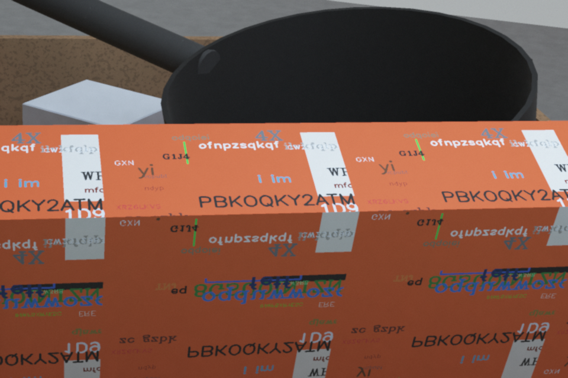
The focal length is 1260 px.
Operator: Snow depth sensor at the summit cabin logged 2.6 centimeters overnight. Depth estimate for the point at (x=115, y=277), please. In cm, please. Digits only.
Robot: 49.5
